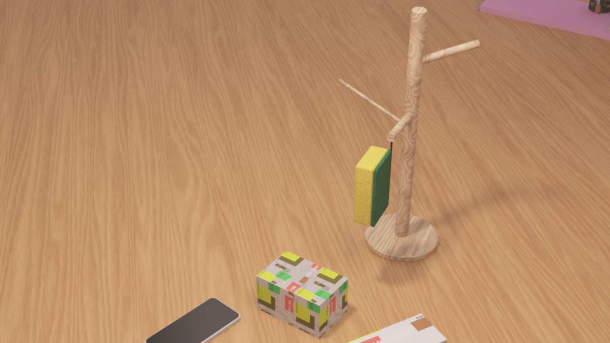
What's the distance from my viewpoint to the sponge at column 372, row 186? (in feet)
4 feet.
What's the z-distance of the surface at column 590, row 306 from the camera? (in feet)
5 feet.
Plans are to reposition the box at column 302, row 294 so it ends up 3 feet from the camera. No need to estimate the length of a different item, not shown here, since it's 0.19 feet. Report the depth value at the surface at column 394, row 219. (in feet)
5 feet.
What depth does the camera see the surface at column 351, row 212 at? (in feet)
5 feet.
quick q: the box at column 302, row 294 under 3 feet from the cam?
No.
